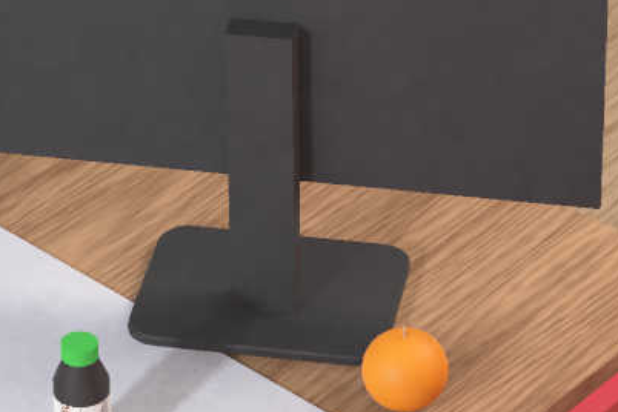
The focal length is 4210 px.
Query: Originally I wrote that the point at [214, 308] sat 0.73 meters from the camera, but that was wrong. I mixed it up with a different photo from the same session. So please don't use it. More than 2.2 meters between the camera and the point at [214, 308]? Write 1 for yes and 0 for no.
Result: 1
